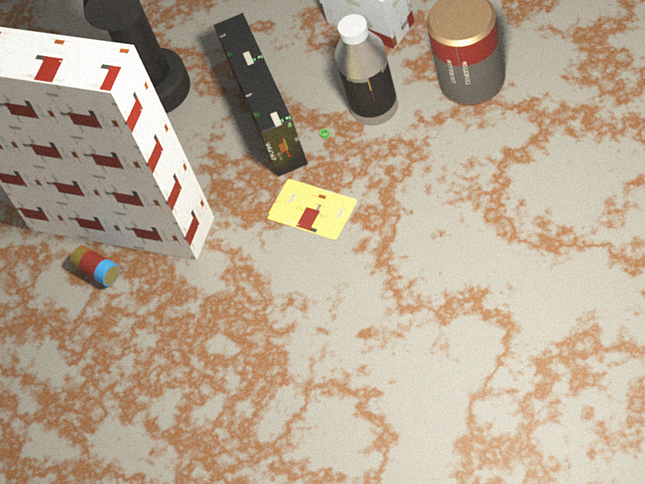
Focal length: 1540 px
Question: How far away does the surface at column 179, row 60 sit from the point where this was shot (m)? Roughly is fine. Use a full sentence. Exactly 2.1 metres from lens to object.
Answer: The surface at column 179, row 60 sits 2.1 metres from the camera.

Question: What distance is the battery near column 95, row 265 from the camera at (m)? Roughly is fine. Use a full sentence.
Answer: The camera is separated from the battery near column 95, row 265 by 2 metres.

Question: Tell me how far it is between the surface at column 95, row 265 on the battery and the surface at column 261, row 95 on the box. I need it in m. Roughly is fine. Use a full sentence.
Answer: Going straight from the surface at column 95, row 265 on the battery to the surface at column 261, row 95 on the box covers 0.3 metres.

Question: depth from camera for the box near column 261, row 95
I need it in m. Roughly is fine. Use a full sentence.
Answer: The depth at the box near column 261, row 95 is 2 metres.

